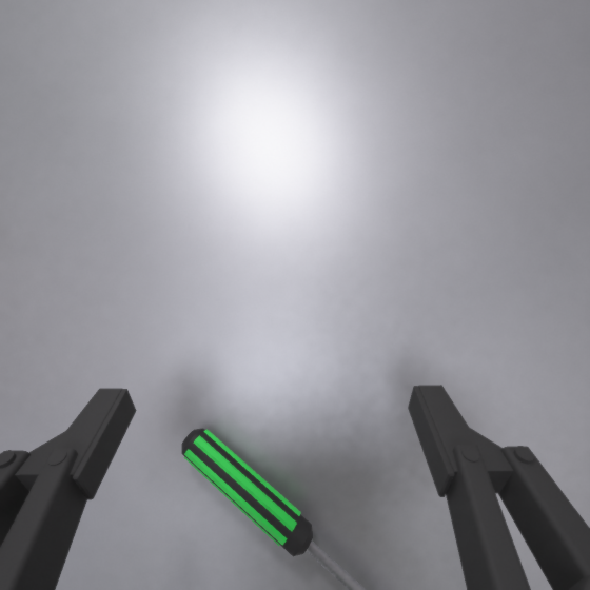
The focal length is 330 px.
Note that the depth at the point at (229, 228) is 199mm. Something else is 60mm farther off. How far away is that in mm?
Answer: 259mm
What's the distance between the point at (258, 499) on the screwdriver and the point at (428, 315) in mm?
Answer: 126mm
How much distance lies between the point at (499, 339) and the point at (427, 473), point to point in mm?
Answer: 77mm
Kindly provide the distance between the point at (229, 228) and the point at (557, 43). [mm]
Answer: 225mm
